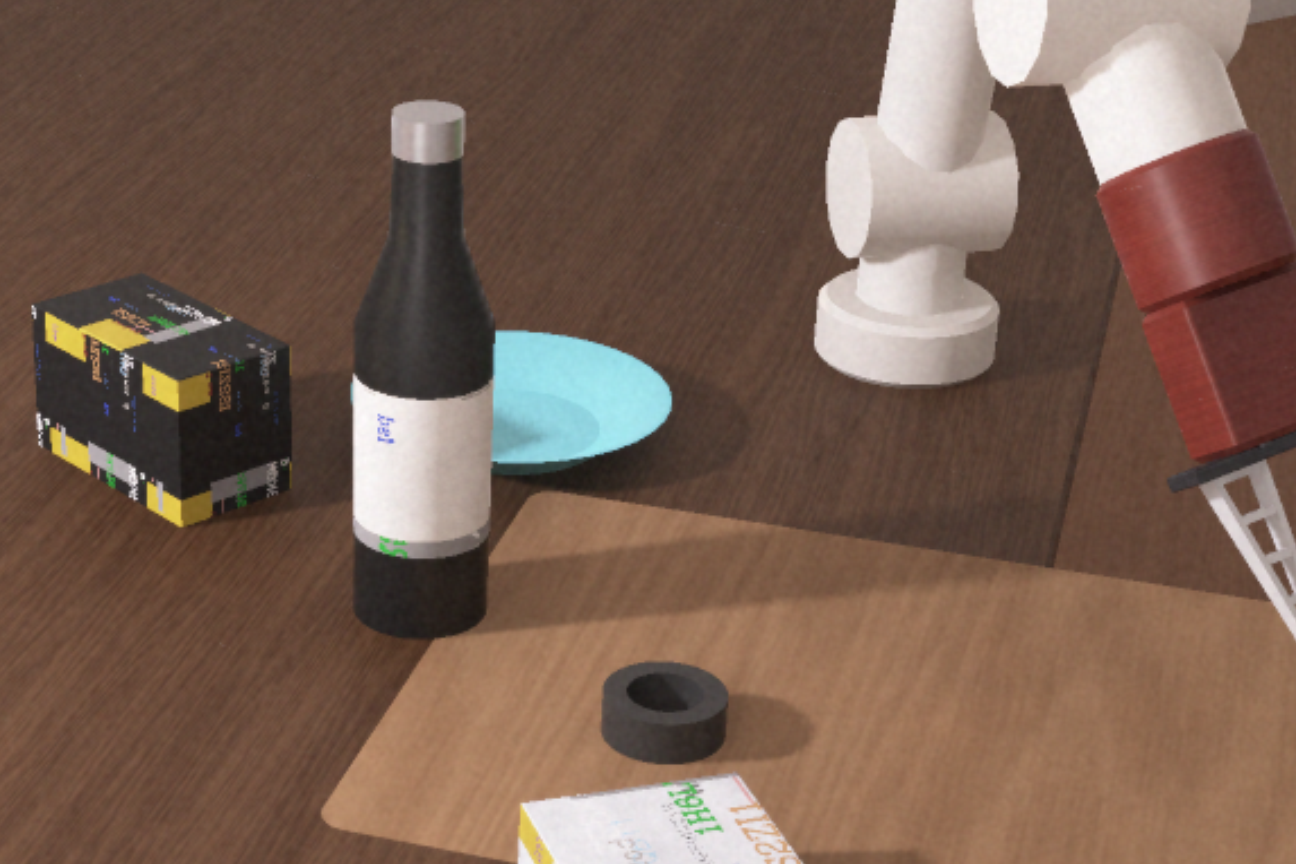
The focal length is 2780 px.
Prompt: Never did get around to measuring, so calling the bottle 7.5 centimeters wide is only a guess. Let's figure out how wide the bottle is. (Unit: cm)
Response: My estimate is 5.7 centimeters.

